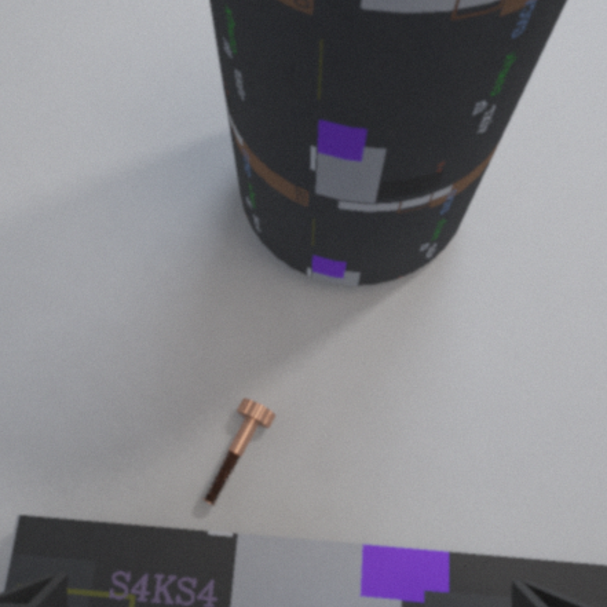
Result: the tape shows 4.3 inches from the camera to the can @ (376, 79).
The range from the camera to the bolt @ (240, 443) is 6.8 inches.
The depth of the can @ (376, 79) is 4.3 inches.
